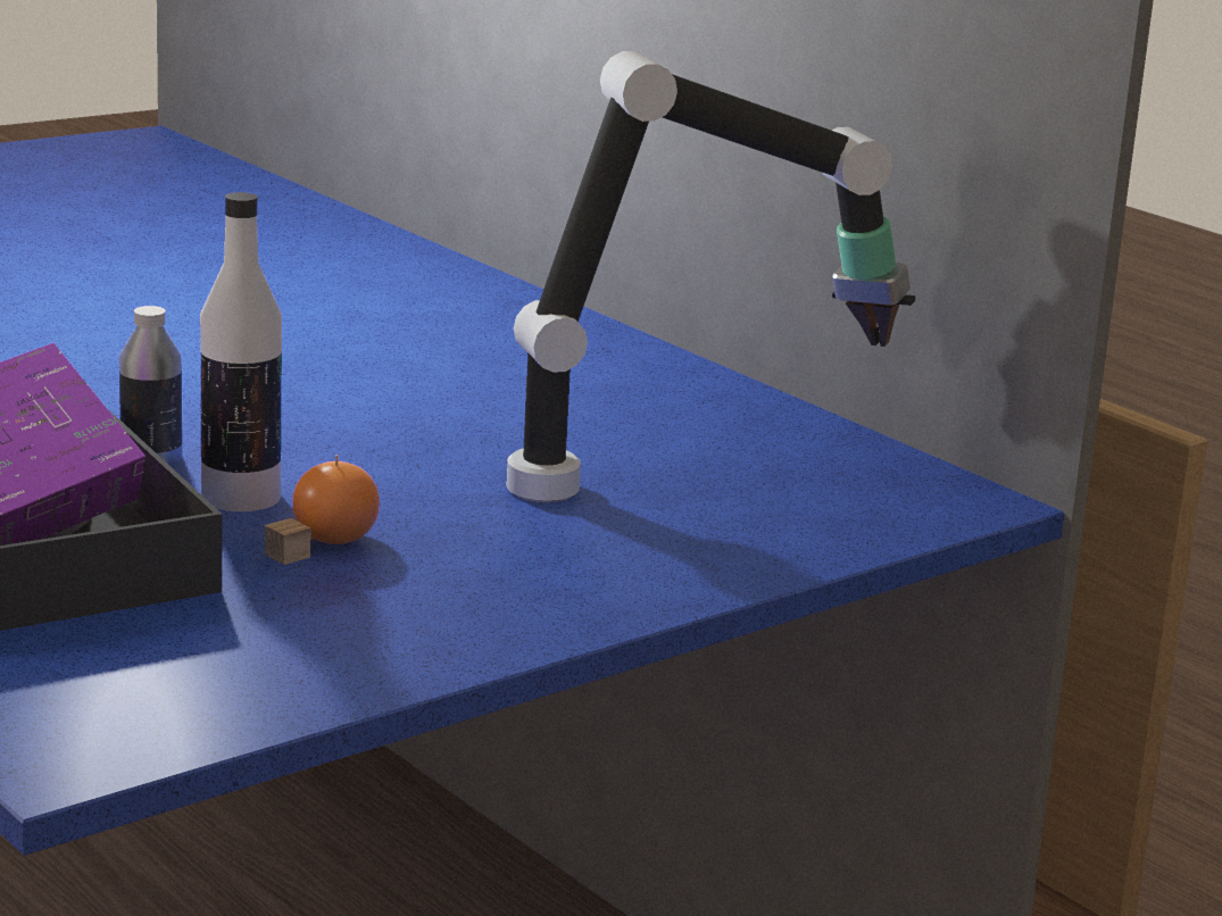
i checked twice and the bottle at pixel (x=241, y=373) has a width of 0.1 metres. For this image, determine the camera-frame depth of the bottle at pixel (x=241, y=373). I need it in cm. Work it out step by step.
True size = 10.0 cm, as given
Edge pixels: (200, 351), (281, 351)
Size in pixels = 281 - 200 = 81 px
Focal length ~ 2410 px
Distance = focal length * true size / size in pixels = 2410 * 10.0 / 81 = 297.5 cm
